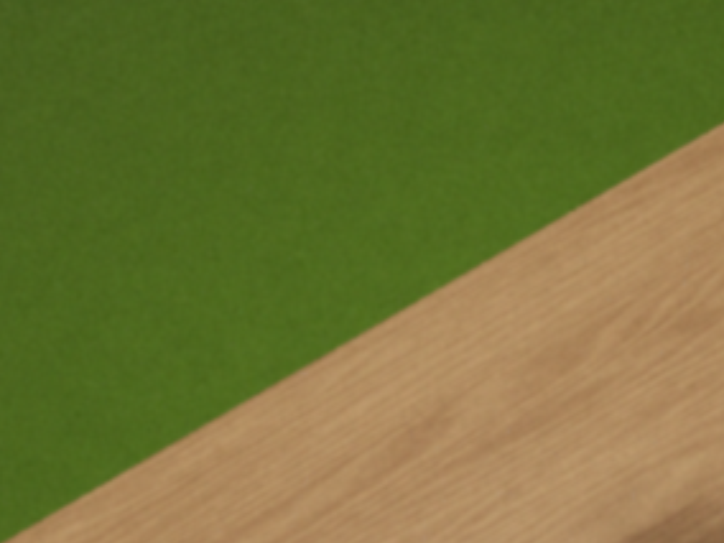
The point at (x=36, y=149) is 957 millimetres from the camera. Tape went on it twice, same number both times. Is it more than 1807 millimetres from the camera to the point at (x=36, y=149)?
No.
